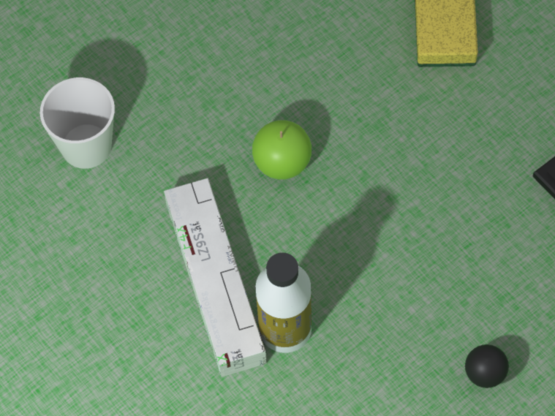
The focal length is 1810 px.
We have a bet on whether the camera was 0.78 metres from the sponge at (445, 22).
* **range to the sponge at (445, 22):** 1.95 metres
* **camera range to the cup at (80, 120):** 1.93 metres
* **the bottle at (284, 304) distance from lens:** 1.72 metres
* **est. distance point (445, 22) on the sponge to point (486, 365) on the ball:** 0.4 metres
